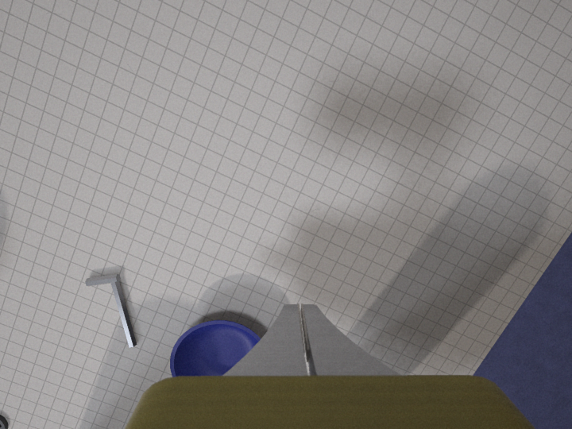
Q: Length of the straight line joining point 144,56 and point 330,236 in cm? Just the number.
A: 18.3
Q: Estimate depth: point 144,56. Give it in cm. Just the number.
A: 22.3
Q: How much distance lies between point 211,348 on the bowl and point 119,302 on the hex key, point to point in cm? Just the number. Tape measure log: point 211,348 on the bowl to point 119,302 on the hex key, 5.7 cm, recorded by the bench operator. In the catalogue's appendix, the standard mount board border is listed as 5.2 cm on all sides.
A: 5.7
